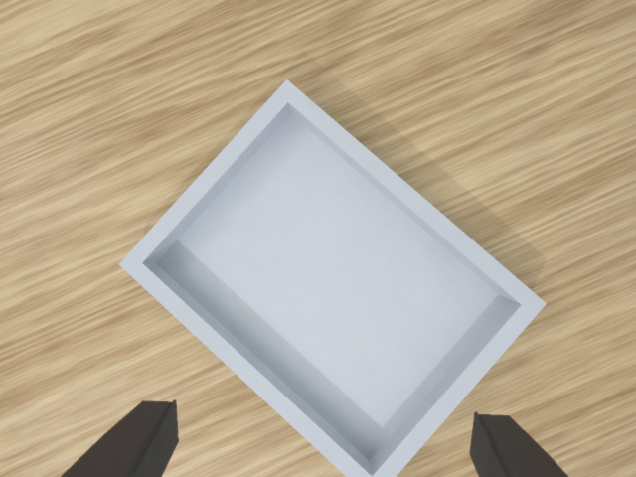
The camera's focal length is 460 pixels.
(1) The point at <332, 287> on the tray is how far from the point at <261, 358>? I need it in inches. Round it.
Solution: 2 inches
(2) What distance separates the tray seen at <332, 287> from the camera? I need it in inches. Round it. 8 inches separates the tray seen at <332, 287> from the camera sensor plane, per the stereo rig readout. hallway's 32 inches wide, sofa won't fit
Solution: 8 inches
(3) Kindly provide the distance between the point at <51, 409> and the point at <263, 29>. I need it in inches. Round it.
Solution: 8 inches
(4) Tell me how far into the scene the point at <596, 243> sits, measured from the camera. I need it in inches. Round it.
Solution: 8 inches
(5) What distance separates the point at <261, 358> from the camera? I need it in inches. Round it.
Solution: 8 inches
